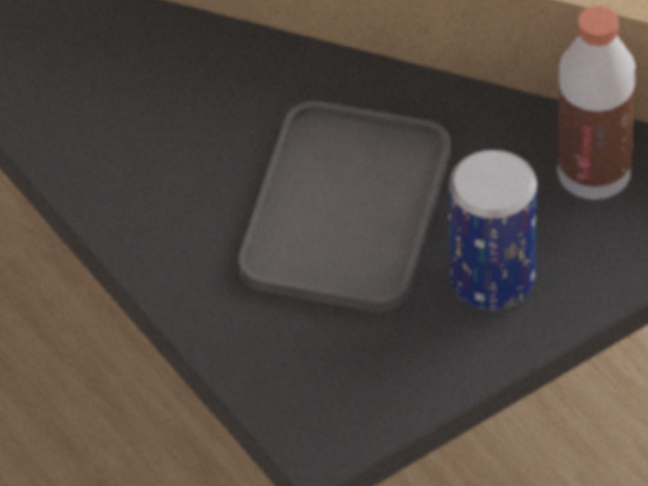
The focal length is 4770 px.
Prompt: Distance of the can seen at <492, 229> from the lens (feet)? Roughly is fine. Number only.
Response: 12

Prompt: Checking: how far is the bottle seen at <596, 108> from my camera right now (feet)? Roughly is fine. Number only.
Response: 12

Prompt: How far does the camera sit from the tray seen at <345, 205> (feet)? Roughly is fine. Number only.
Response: 12

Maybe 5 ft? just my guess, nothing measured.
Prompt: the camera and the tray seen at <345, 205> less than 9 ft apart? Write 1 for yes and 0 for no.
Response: 0

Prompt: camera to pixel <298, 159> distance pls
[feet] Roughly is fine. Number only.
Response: 12

